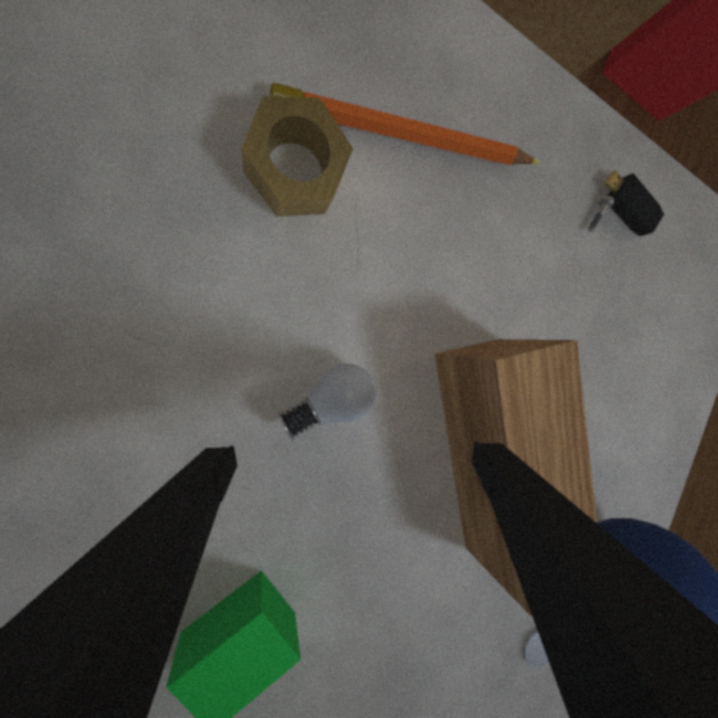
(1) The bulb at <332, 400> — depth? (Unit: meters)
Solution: 0.121 metres
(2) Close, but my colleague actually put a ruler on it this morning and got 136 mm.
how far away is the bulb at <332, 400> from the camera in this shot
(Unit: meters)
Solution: 0.136 metres
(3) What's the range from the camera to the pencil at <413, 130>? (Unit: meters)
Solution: 0.151 metres
